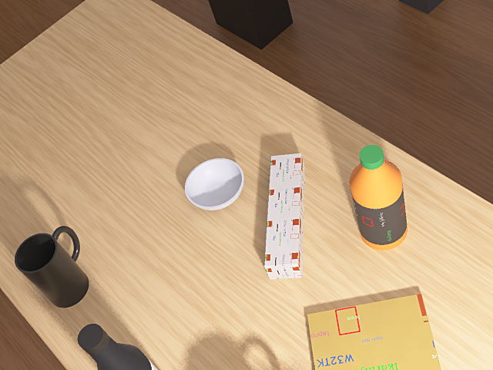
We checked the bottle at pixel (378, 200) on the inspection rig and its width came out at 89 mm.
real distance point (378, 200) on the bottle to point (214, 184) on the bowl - 446 mm
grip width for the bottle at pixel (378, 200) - 89 mm
